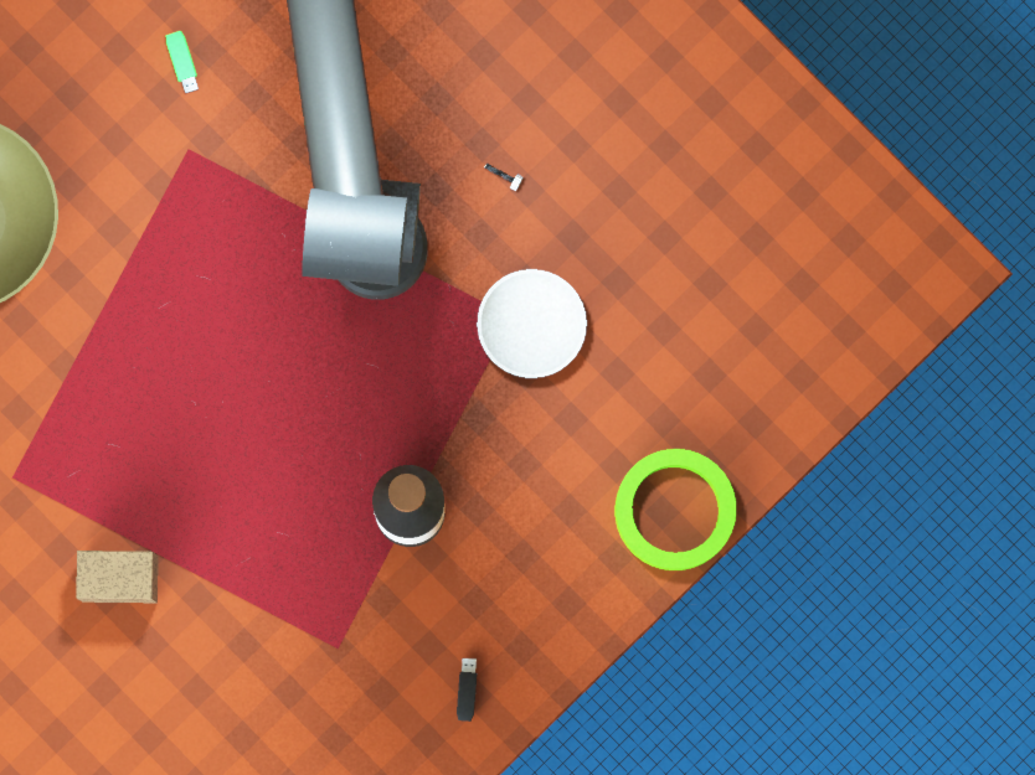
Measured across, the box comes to 0.04 meters.
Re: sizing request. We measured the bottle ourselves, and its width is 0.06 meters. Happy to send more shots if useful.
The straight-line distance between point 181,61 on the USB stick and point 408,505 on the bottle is 0.52 meters.
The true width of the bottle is 0.06 meters.
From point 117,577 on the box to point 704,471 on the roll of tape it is 0.52 meters.
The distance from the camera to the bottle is 3.5 meters.
